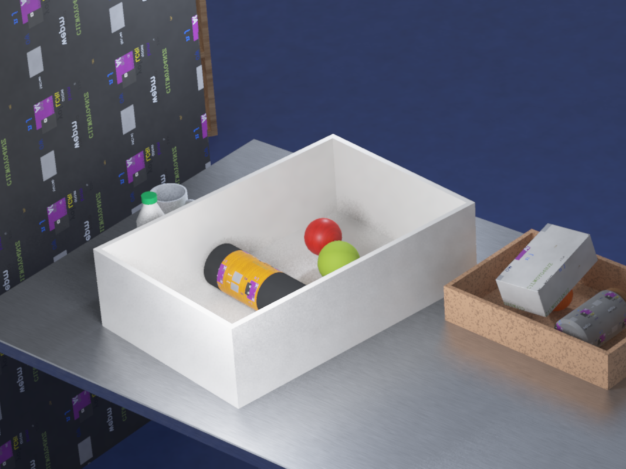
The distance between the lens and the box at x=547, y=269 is 4.72 metres.
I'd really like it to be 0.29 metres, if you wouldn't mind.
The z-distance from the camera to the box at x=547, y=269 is 4.72 metres.
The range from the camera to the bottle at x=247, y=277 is 4.84 metres.
